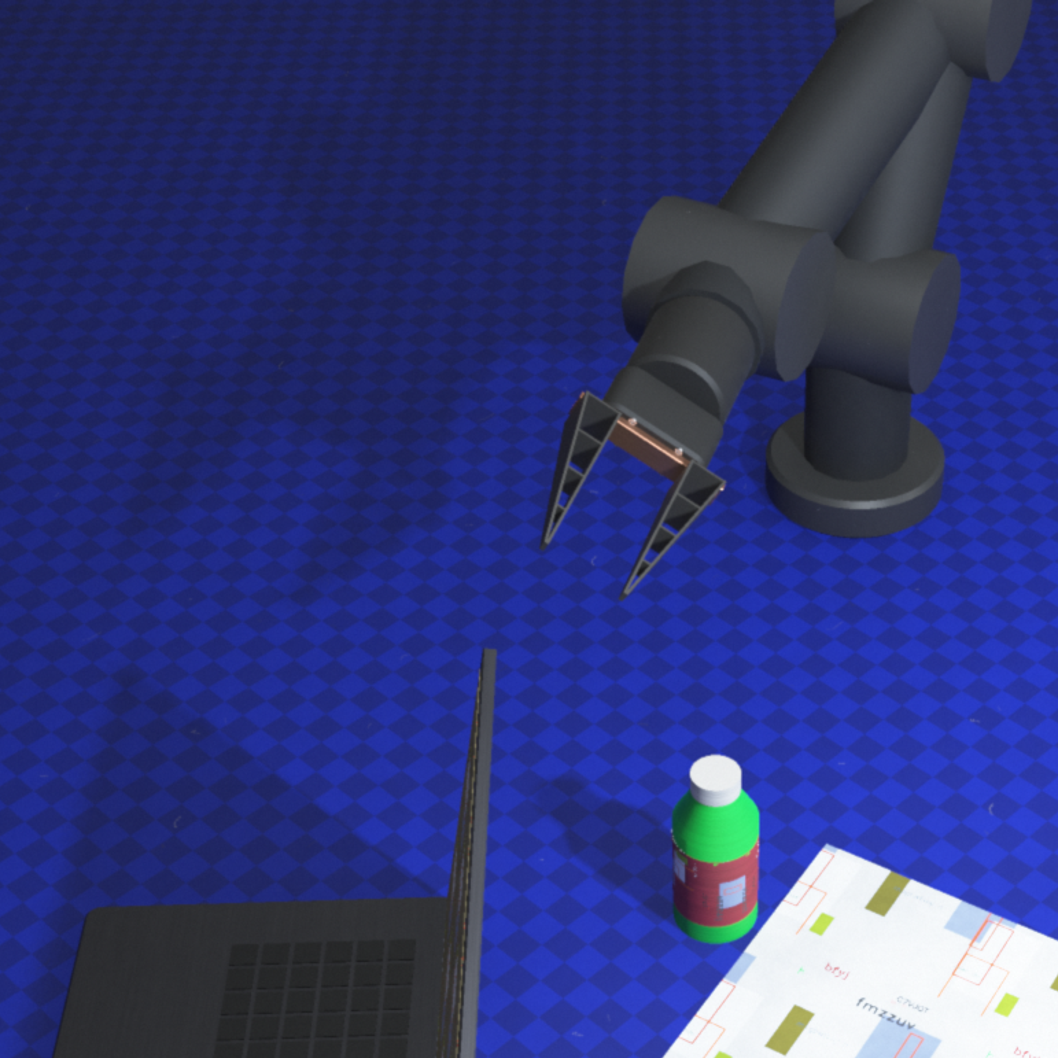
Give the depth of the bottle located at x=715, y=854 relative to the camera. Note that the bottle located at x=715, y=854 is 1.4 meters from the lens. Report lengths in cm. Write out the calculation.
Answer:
Depth = 140.0 cm (your figure)
No estimate is needed, so the answer is 140.0 cm.
